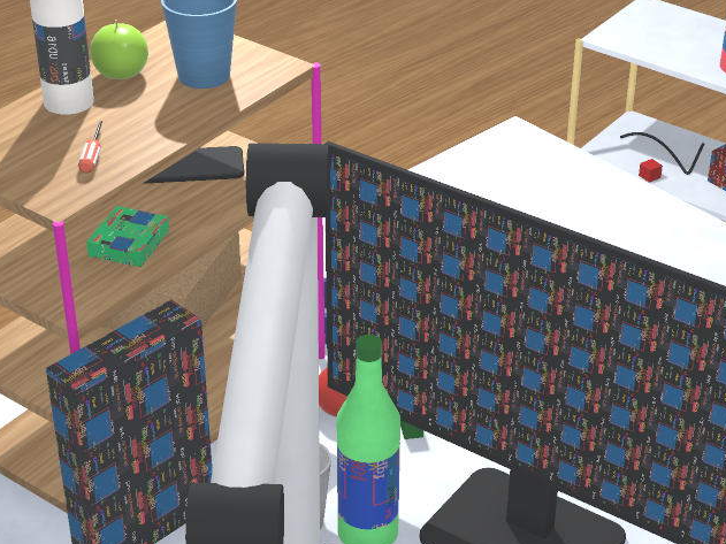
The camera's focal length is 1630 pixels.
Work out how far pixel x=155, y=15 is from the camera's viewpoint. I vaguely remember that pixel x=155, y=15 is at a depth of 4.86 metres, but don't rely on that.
About 5 metres.
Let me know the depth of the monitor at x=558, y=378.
About 1.85 metres.
